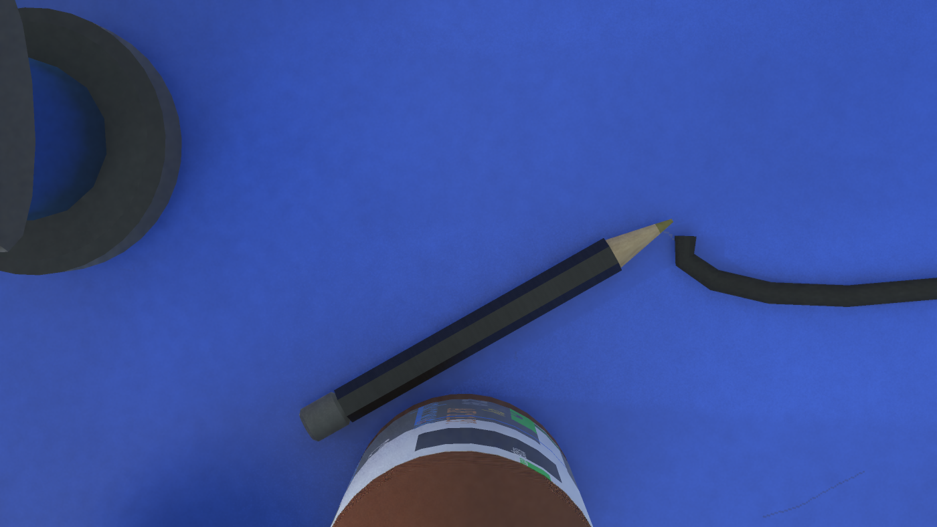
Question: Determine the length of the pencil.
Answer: 12 centimeters

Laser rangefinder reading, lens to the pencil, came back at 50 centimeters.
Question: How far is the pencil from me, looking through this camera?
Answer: 50 centimeters

